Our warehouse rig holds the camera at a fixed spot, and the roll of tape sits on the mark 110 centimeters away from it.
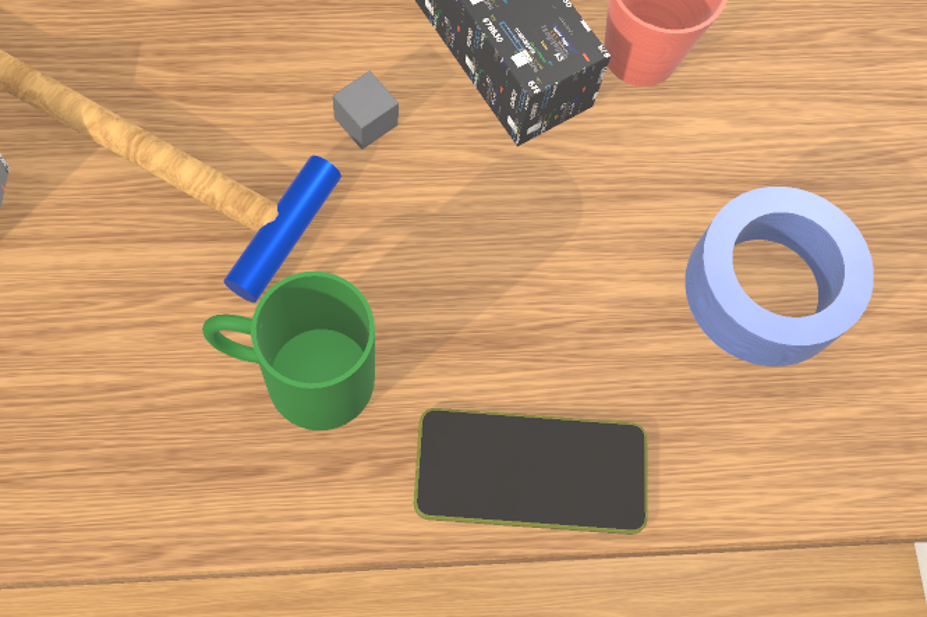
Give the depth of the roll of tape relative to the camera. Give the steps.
Depth: about 110.0 cm (given)
Answer: 110.0 cm
